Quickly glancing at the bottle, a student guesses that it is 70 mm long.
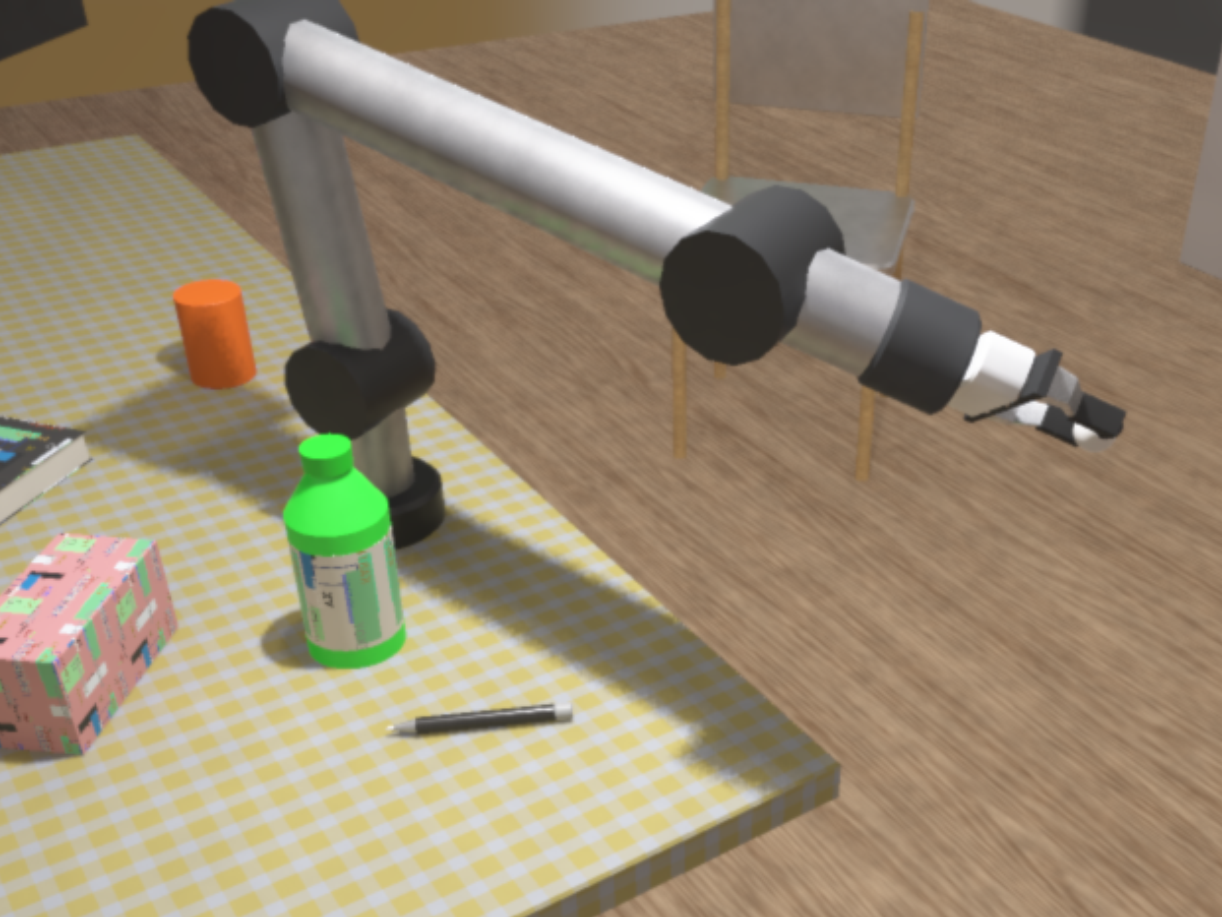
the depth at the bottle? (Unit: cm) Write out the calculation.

True size ≈ 15.3 cm
Edges: (322, 435), (361, 667)
Apparent size = sqrt((361 - 322)^2 + (667 - 435)^2) = 235 px
Focal length ≈ 1430 px
Distance = focal length * true size / apparent size = 1430 * 15.3 / 235 = 93.1 cm
